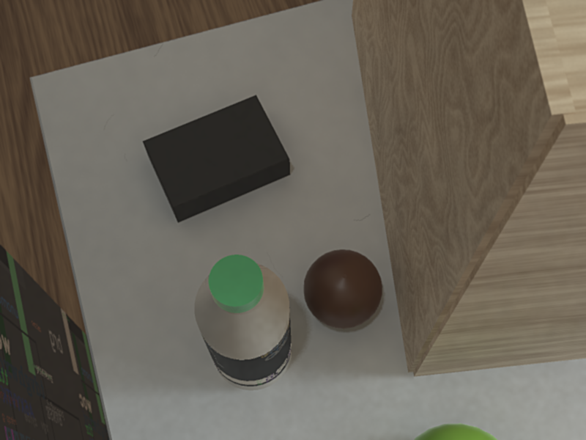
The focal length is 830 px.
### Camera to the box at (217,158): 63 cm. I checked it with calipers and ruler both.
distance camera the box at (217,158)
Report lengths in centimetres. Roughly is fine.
63 cm

